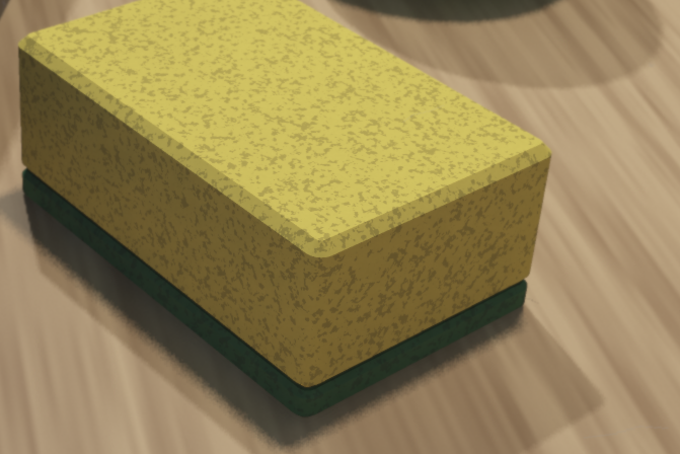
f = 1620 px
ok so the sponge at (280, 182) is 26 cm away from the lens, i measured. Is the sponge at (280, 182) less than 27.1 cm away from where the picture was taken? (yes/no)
Yes.

